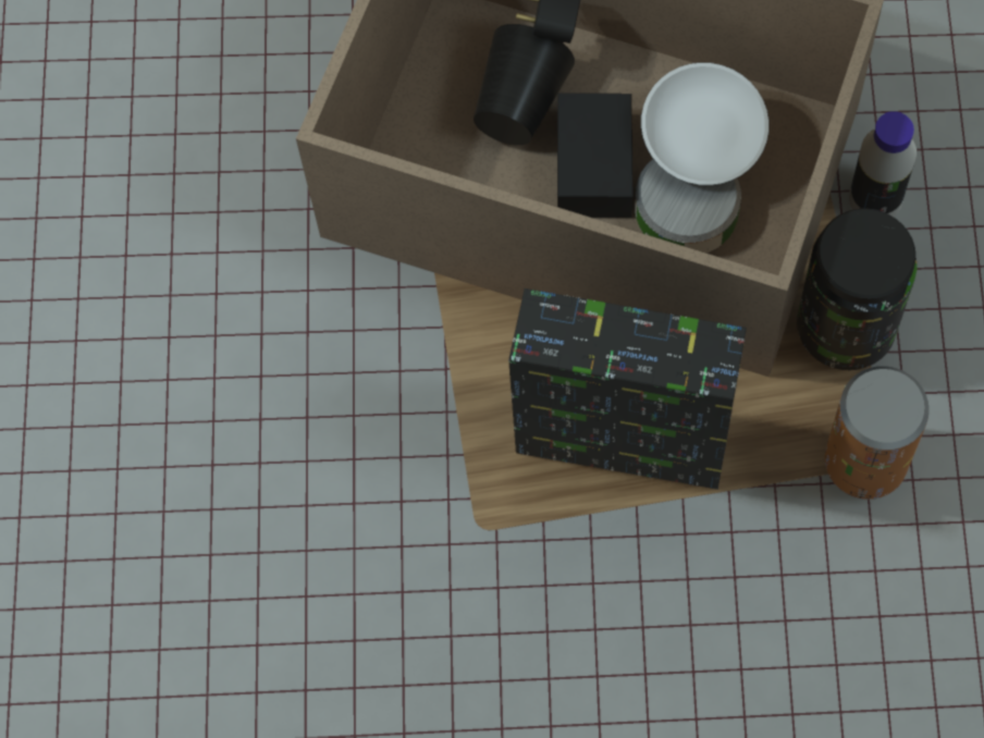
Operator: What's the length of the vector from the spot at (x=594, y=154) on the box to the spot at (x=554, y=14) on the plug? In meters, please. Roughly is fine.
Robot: 0.1 m
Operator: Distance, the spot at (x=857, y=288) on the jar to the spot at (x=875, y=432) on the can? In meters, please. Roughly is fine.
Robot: 0.1 m
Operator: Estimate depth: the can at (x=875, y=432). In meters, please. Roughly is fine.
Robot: 1.6 m
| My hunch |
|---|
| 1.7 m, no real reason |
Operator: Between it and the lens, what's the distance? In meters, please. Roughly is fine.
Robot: 1.6 m
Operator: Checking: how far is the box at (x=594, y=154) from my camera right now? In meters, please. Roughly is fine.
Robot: 1.8 m
